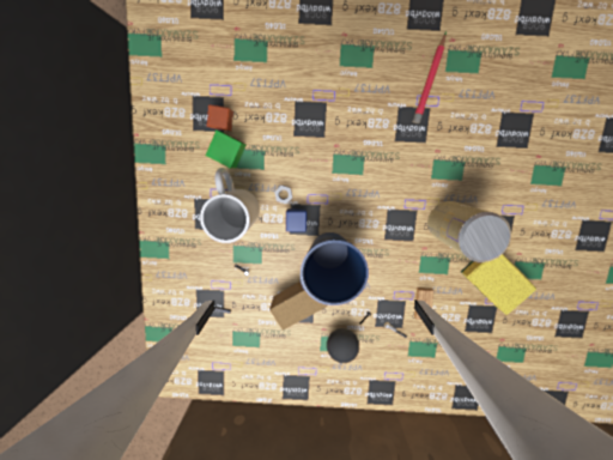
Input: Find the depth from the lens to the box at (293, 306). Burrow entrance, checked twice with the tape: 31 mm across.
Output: 503 mm
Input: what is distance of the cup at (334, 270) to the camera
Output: 531 mm
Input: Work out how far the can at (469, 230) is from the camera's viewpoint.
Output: 403 mm
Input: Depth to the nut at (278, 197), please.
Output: 507 mm
